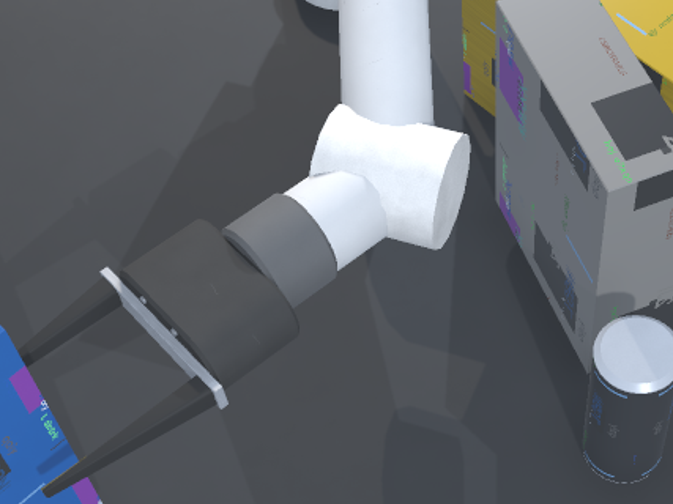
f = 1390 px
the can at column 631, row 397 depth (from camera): 80.8cm
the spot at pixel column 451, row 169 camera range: 89.2cm
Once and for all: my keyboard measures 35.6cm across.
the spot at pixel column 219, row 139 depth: 110.5cm
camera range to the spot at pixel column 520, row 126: 91cm
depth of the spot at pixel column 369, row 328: 99.5cm
